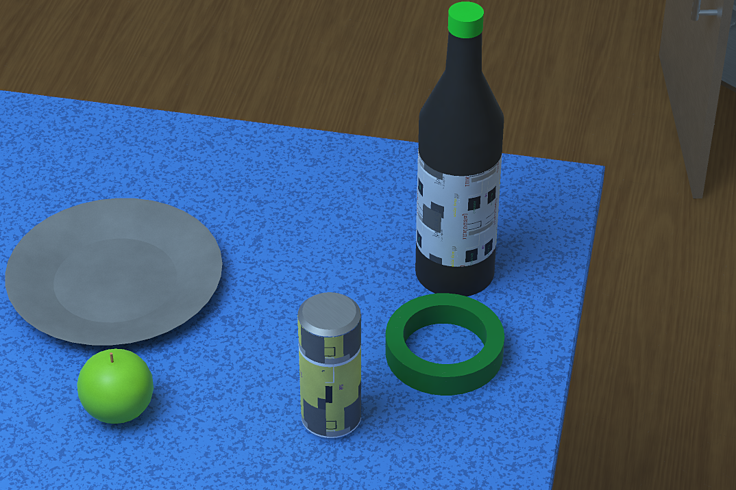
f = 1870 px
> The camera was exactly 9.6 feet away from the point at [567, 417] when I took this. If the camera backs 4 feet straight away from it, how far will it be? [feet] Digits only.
13.6
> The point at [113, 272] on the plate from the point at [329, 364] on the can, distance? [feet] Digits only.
1.2
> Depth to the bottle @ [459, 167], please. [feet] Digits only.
6.4
